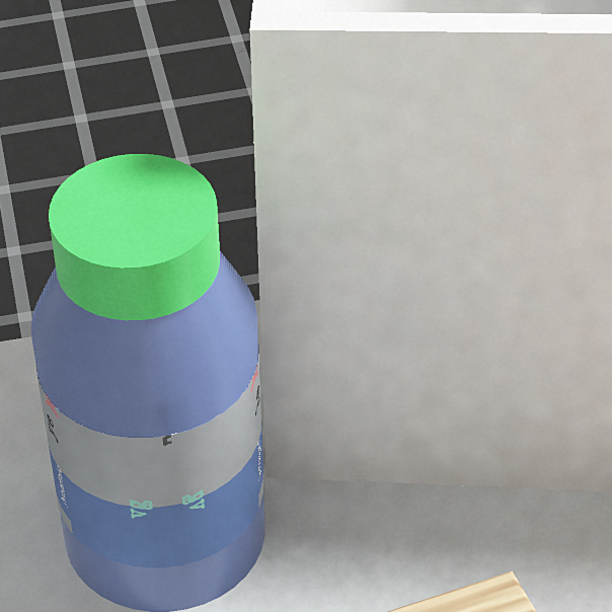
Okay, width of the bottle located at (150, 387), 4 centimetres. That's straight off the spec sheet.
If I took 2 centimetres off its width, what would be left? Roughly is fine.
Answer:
2 centimetres.
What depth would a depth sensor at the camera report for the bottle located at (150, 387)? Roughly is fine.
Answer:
33 centimetres.
